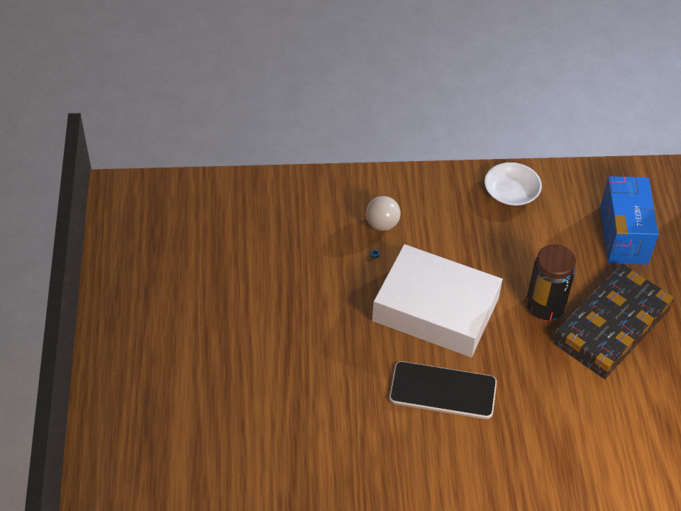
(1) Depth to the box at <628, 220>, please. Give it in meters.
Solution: Measured from the camera, the box at <628, 220> is 2m away.
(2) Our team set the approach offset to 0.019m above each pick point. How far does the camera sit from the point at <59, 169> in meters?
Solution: Measured from the camera, the point at <59, 169> is 3.3m away.
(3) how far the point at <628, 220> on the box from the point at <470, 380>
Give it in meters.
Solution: The vector from the point at <628, 220> on the box to the point at <470, 380> has a length of 0.4m.
